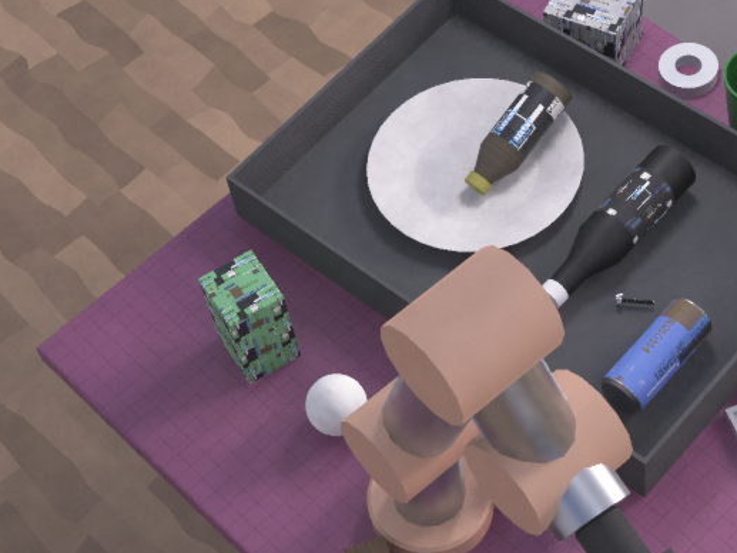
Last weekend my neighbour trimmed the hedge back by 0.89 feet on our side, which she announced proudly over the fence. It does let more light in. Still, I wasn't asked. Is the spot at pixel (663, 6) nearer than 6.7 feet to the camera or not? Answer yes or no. no
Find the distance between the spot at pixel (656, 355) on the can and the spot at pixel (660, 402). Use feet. 0.2 feet
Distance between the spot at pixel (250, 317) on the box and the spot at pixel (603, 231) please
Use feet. 1.3 feet
